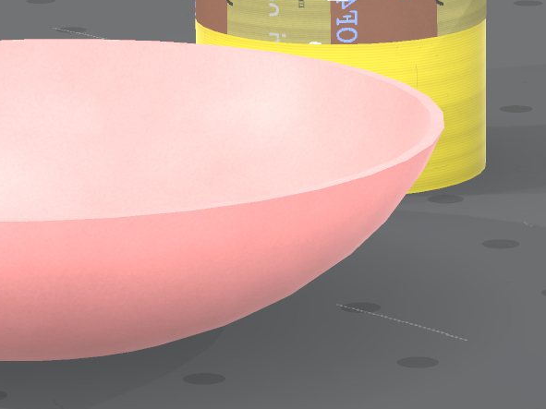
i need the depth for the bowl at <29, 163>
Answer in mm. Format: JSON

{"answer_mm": 1079}

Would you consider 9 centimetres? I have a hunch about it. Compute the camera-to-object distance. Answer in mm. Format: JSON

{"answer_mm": 1079}

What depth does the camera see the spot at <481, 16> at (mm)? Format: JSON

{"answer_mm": 1134}

